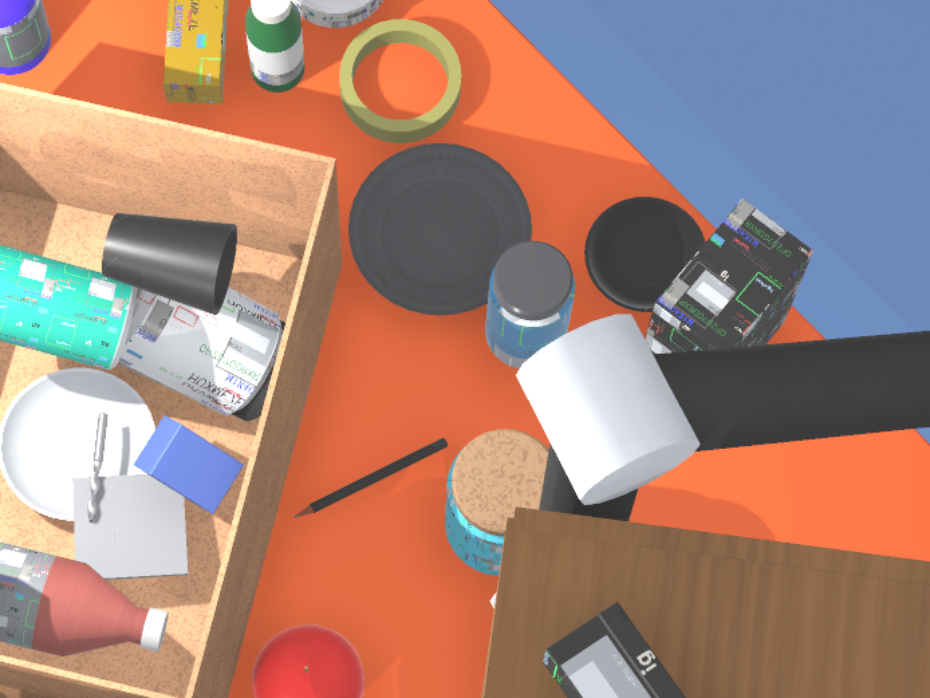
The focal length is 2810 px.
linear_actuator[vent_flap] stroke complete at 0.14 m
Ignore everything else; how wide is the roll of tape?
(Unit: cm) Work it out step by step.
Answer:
Depth ≈ 219.6 cm
Edge pixels: (341, 81), (460, 81)
Span in pixels = 460 − 341 = 119 px
Physical span = depth × span in pixels / focal length = 219.6 × 119 / 2810 = 9.3 cm
